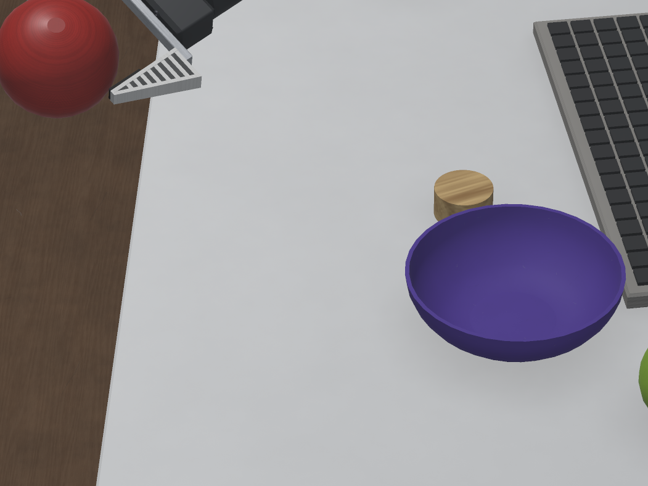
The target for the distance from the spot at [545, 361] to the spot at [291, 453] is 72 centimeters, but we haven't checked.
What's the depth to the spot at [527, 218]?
202 centimeters

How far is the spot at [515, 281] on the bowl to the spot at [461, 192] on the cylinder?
9 centimeters

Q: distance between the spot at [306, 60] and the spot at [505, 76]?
16 centimeters

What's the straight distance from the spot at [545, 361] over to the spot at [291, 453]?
20 centimeters

